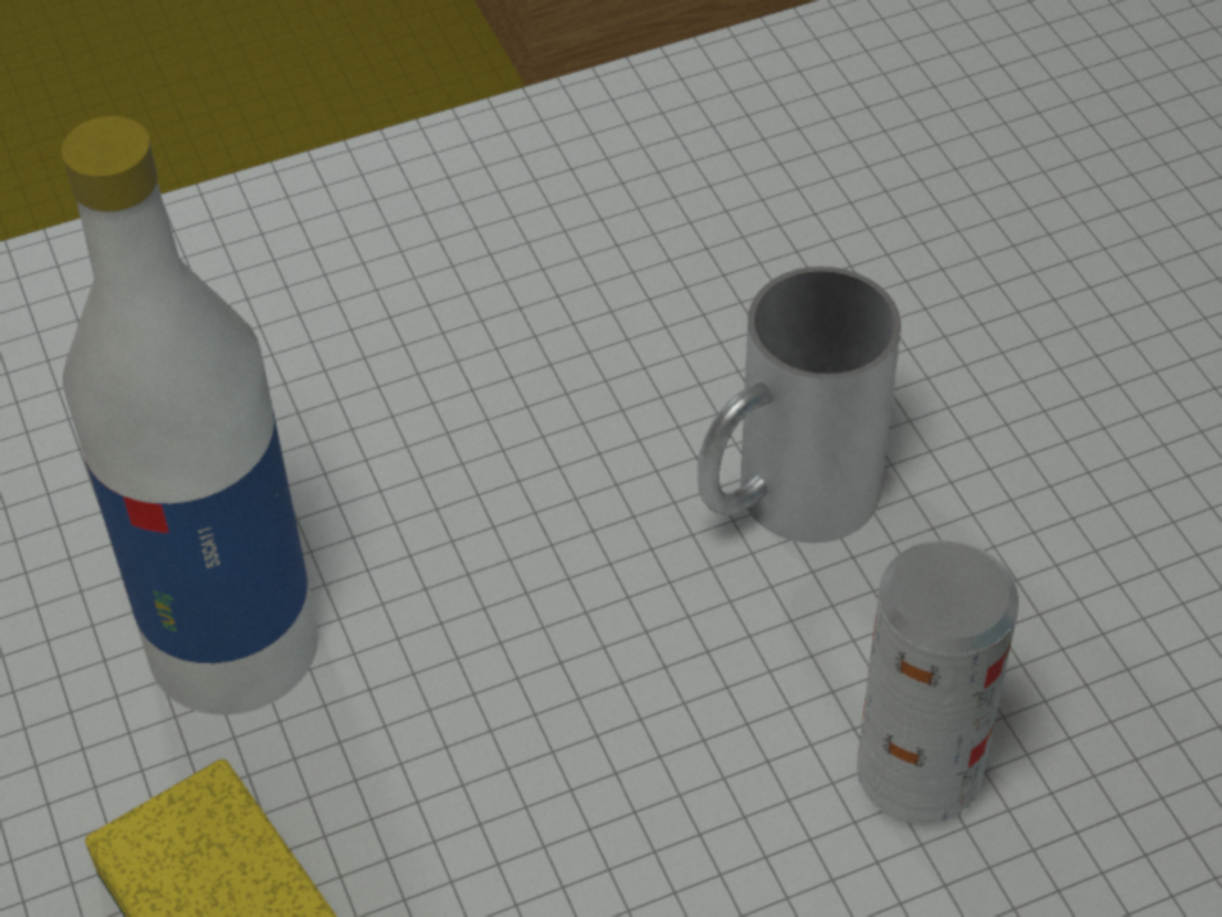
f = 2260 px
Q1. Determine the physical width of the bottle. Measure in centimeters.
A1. 7.4 centimeters, roughly.

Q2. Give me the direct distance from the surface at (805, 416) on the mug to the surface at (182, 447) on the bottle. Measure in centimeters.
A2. They're about 27.5 centimeters apart.

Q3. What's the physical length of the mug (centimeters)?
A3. Looks like 12.9 centimeters.

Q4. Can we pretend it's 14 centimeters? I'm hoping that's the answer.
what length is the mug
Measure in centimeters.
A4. Estimated 12.9 centimeters.

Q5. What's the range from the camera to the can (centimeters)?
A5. The depth is 86 centimeters.

